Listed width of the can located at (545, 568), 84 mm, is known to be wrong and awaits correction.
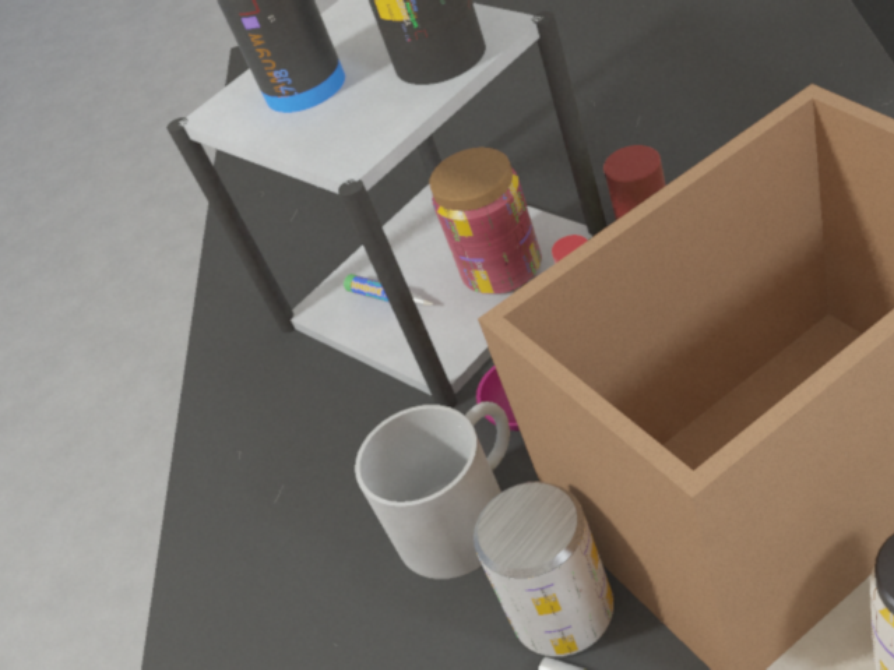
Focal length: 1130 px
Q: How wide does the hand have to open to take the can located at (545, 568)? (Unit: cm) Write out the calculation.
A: Depth ≈ 72.9 cm
Edges: (496, 593), (594, 546)
Apparent span = √((594 - 496)² + (593 - 546)²) = 109 px
True span = depth · apparent span / focal length = 72.9 · 109 / 1130 = 7.0 cm
